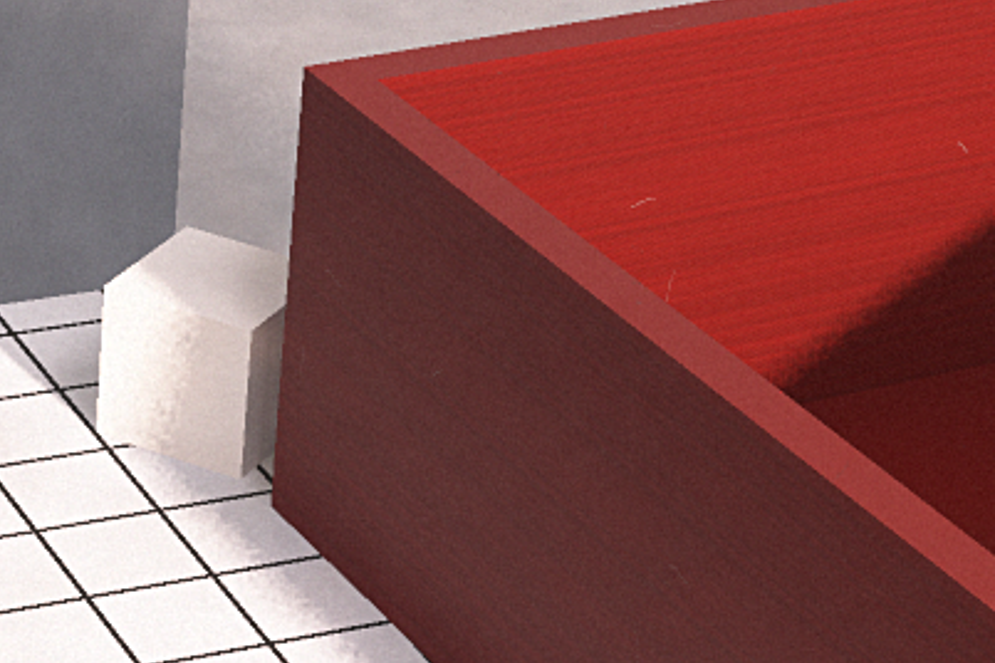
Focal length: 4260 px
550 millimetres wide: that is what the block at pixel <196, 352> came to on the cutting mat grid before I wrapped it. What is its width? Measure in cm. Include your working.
550 millimetres can't be right, so I'll go by the picture.
Distance ~ 67.1 cm
Edges: (103, 344), (280, 357)
Apparent span = sqrt((280 - 103)**2 + (357 - 344)**2) = 177 px
Real span = distance * apparent span / focal length = 67.1 * 177 / 4260 = 2.8 cm
